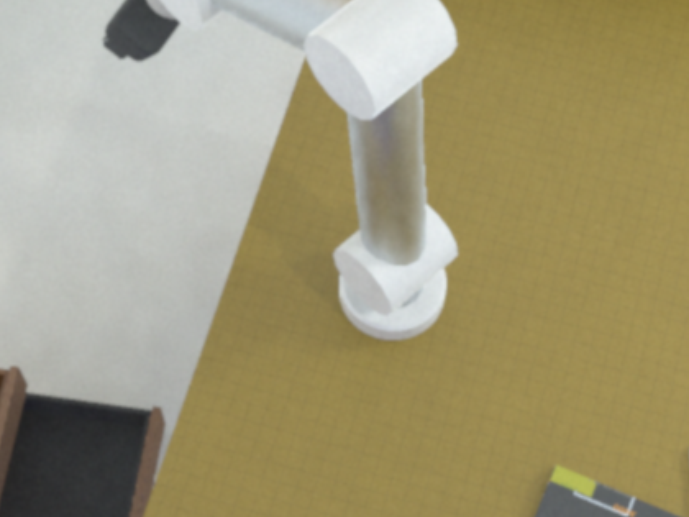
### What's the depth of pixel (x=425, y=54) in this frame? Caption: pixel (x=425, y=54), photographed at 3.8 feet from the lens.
3.8 feet

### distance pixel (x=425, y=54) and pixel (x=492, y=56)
1.6 feet

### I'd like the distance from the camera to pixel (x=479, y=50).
5.4 feet

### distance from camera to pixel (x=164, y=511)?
4.7 feet

